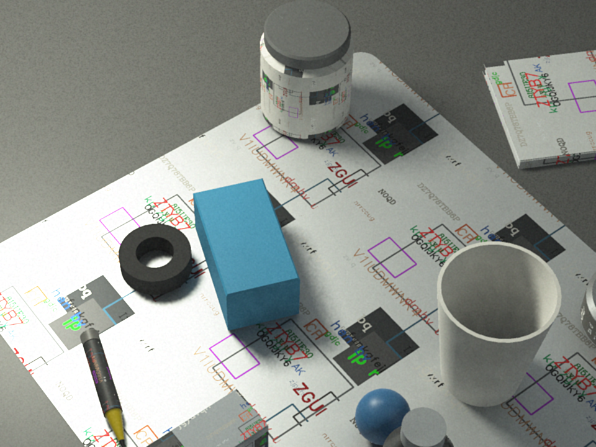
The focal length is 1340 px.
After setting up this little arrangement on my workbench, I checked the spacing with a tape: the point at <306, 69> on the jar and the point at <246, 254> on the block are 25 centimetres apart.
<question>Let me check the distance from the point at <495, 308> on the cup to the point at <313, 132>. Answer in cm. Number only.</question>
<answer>35.5</answer>
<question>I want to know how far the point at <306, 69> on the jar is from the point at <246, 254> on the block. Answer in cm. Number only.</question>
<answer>25</answer>
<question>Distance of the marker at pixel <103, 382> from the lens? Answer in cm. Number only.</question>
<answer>144.4</answer>
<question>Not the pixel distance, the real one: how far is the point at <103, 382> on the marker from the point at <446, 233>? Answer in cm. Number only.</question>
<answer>44.9</answer>
